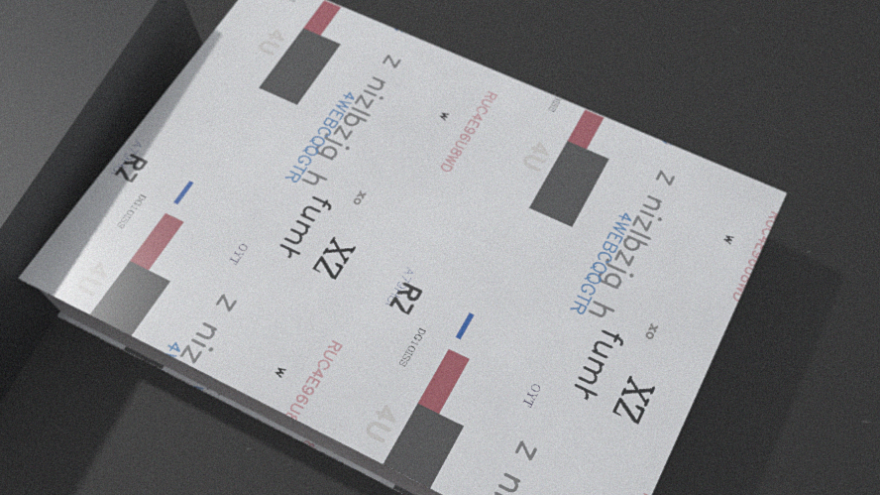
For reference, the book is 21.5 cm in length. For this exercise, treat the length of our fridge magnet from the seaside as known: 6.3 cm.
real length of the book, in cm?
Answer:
21.5 cm
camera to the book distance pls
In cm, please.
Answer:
~32.4 cm
